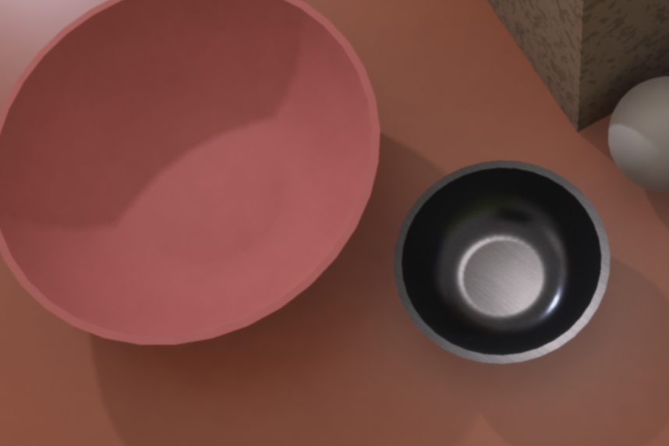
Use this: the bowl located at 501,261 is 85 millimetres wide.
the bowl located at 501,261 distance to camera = 464 millimetres
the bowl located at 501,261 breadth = 85 millimetres
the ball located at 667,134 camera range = 430 millimetres
